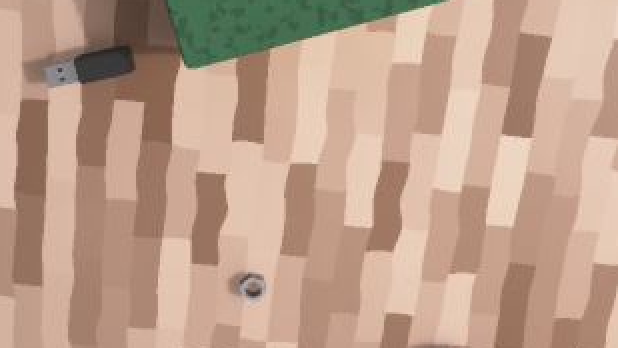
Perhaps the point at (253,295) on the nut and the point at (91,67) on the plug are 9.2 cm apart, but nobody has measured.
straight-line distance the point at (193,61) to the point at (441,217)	12.2 cm
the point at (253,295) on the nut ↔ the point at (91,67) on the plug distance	11.2 cm
